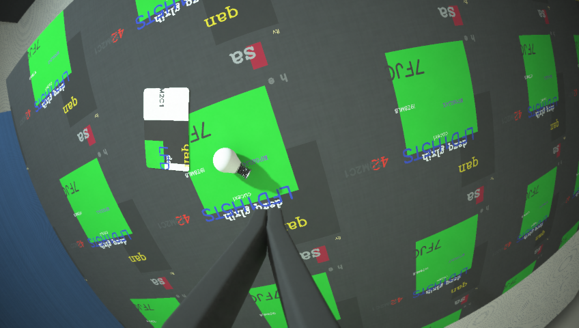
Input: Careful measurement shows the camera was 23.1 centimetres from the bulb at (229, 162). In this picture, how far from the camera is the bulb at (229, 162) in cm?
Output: 23.1
